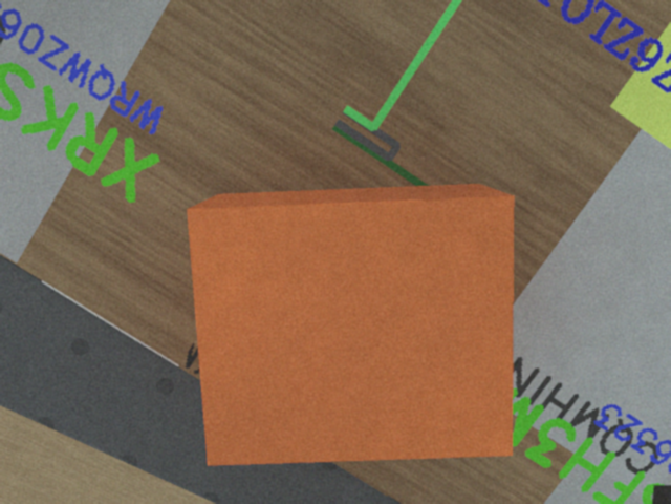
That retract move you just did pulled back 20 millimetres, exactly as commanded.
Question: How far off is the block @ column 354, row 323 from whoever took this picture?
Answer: 133 millimetres

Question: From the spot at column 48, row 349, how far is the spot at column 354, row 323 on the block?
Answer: 88 millimetres

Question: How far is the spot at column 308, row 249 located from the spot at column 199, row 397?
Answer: 65 millimetres

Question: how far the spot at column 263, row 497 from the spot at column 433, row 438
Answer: 63 millimetres

